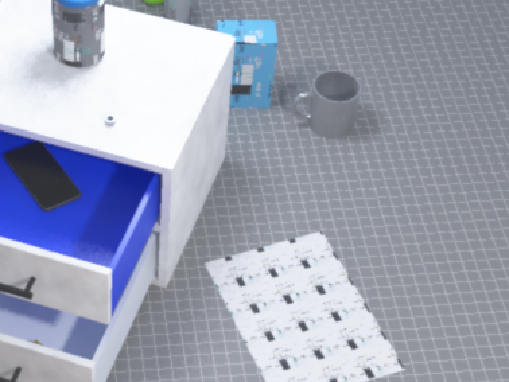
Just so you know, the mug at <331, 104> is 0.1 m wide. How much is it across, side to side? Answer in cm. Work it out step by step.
Actual size ≈ 10.0 cm (your figure)
No estimate is needed, so the answer is 10.0 cm.
